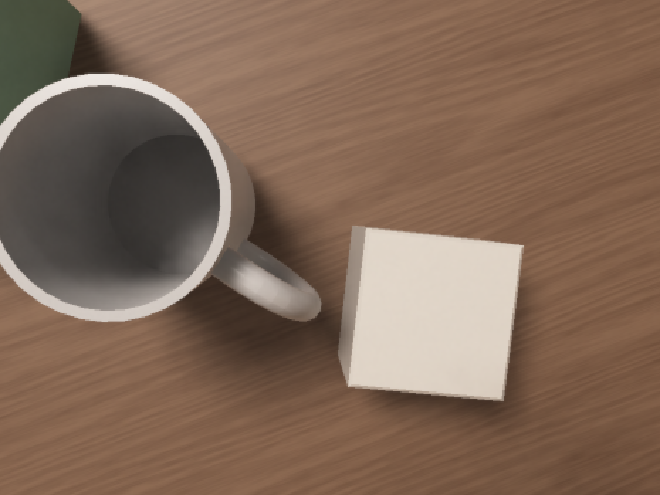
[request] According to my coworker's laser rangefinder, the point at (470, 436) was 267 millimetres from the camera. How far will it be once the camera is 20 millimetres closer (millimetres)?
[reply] 247 millimetres
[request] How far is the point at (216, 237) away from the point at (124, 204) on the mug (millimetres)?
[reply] 107 millimetres
